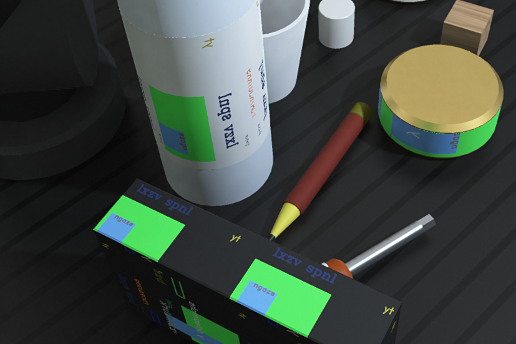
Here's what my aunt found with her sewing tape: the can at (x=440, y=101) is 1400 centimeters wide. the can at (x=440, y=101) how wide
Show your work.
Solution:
1400 centimeters can't be right, so I'll go by the picture.
Depth: about 50.1 cm
Edges: (380, 86), (498, 116)
Size in pixels = sqrt((498 - 380)^2 + (116 - 86)^2) = 122 px
Focal length: about 730 px
True size = depth * size in pixels / focal length = 50.1 * 122 / 730 = 8.4 cm
